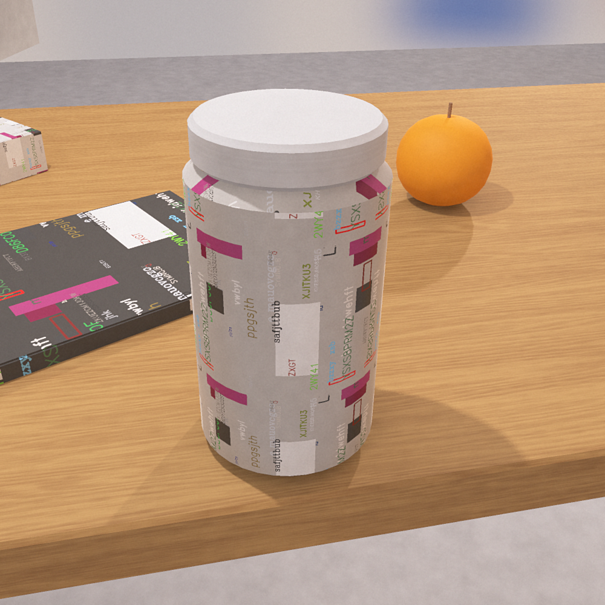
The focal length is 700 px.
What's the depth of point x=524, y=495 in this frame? 29.9 cm.
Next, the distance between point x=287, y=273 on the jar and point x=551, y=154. 46.2 cm.
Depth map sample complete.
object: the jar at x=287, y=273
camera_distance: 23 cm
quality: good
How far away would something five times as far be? 115 cm.
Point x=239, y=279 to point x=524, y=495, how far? 16.3 cm.
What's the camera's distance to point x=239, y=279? 23.5 cm.
